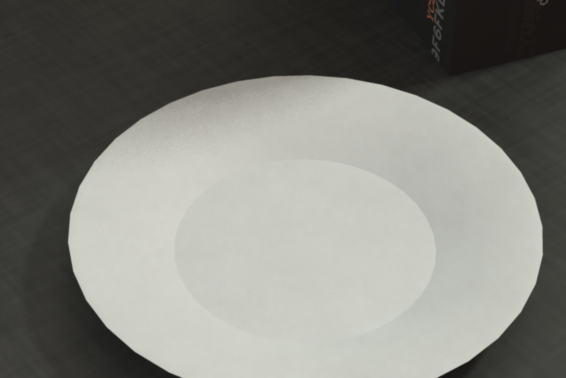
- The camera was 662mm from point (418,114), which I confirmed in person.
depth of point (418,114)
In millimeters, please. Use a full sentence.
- Point (418,114) has a depth from the camera of 662mm.
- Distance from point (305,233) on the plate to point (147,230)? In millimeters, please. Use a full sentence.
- Point (305,233) on the plate and point (147,230) are 67mm apart.
